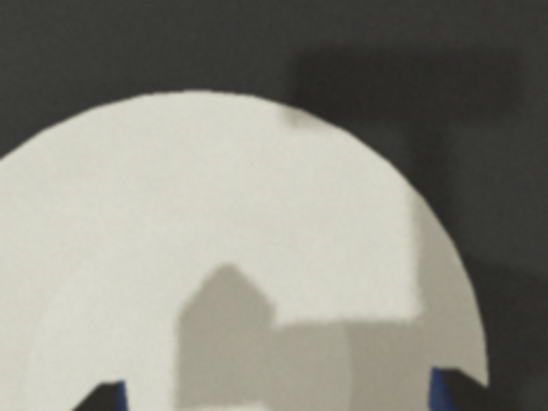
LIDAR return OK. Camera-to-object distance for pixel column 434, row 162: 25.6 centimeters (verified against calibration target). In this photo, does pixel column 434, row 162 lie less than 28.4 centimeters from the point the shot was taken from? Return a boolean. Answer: True
